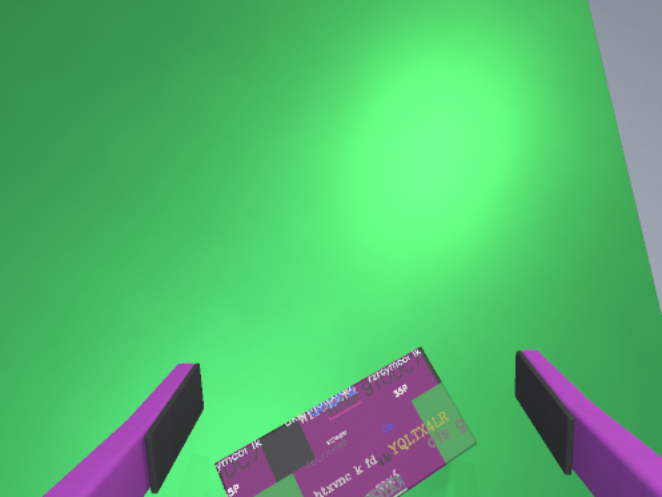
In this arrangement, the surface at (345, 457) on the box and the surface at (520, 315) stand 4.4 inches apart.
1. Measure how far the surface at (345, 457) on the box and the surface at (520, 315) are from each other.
Straight line: 4.4 inches.
